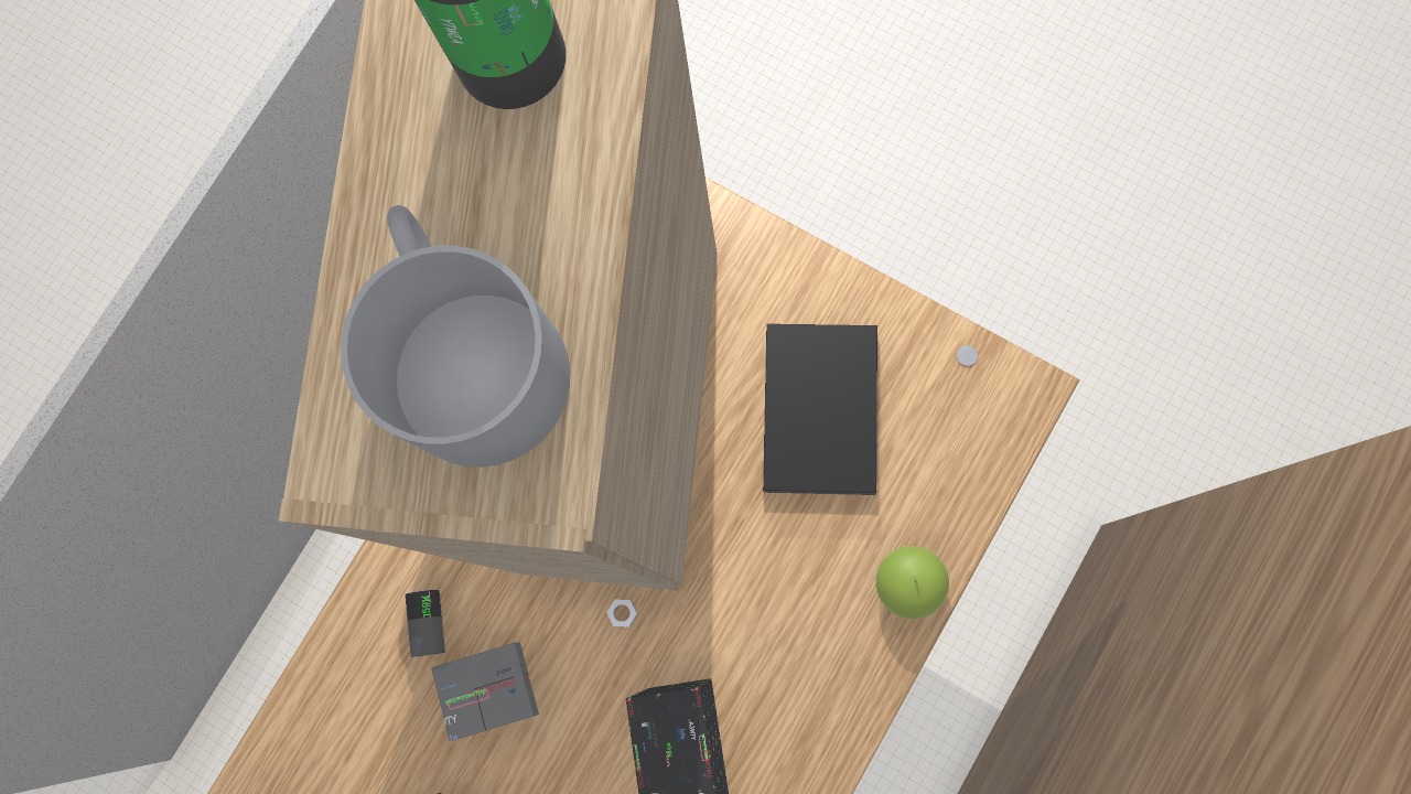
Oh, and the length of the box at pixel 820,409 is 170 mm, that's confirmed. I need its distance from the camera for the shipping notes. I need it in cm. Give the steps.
Actual size = 17.0 cm (as stated)
Edge pixels: (819, 492), (822, 324)
Size in pixels = √((822 − 819)² + (492 − 324)²) = 168 px
Focal length ≈ 1270 px
Depth = focal length × actual size / size in pixels = 1270 × 17.0 / 168 = 128.5 cm
